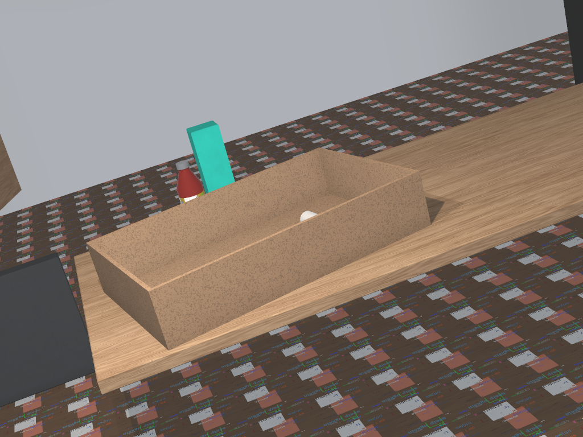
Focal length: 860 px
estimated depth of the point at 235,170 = 5.62 m
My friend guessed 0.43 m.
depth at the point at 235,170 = 5.62 m
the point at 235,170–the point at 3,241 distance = 1.55 m
